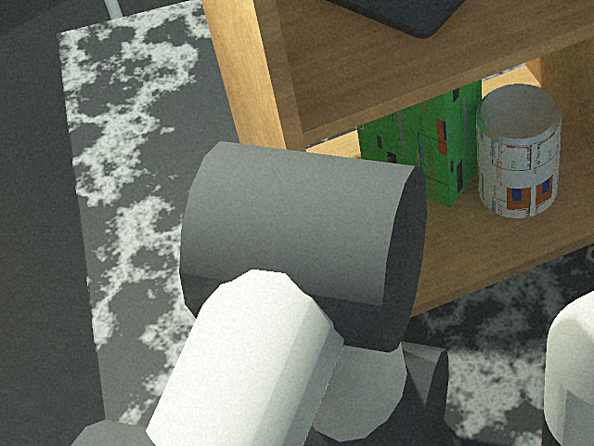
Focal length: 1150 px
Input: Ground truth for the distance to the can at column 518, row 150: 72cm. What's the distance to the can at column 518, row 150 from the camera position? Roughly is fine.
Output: 72cm
